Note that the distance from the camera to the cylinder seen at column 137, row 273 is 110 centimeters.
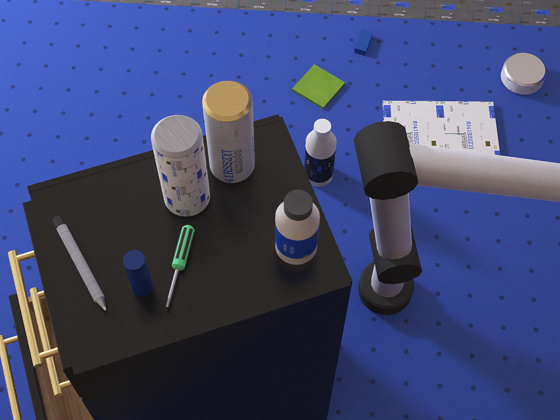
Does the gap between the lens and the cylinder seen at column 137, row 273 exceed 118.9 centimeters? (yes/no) no
